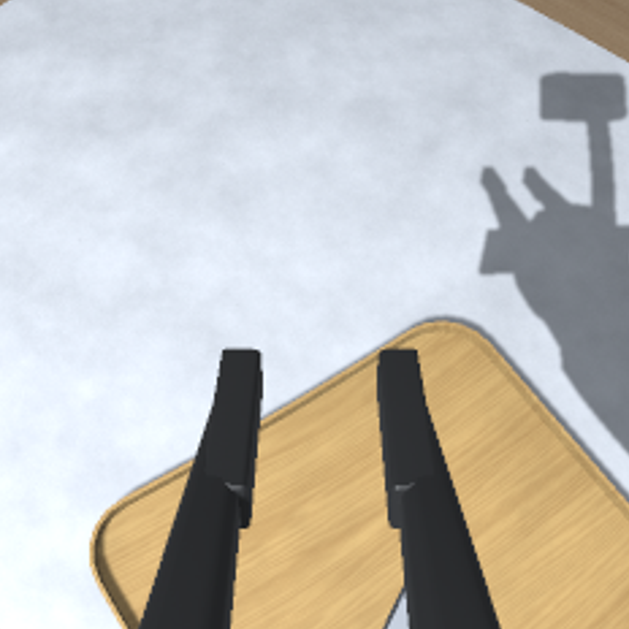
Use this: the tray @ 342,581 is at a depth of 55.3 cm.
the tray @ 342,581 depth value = 55.3 cm
